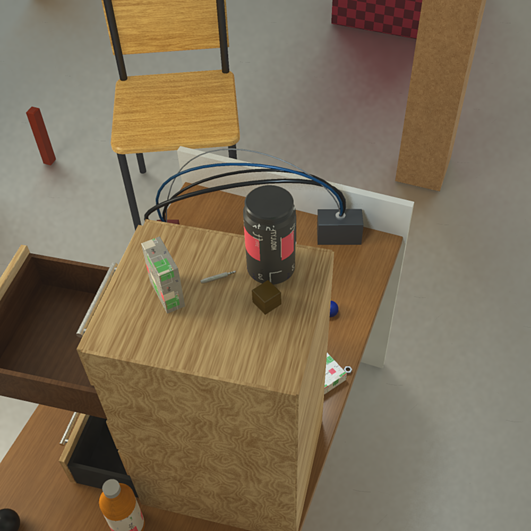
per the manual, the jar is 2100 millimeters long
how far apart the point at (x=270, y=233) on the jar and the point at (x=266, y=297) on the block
I'd say 97 millimeters.
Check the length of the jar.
About 145 millimeters, going by the photo. Is 2100 millimeters a typo?
